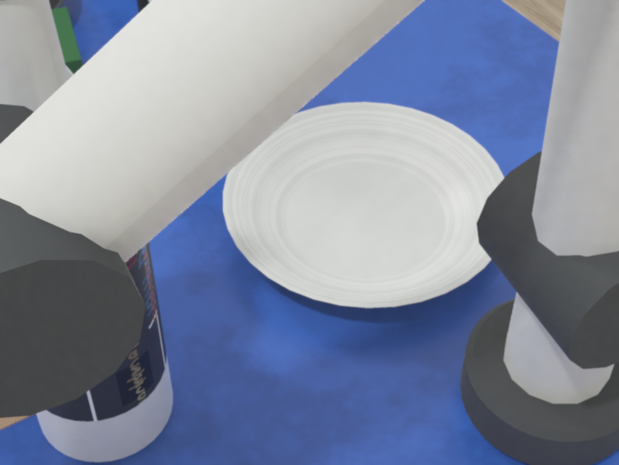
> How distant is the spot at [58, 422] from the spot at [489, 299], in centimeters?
27 centimetres
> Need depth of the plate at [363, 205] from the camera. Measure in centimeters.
72.1 centimetres
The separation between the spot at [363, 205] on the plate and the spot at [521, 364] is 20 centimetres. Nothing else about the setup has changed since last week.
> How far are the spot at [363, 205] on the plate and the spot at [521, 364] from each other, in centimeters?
20 centimetres
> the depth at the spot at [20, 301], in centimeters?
36.2 centimetres
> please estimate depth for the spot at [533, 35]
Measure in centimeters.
90.7 centimetres
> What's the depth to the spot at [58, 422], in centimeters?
60.5 centimetres
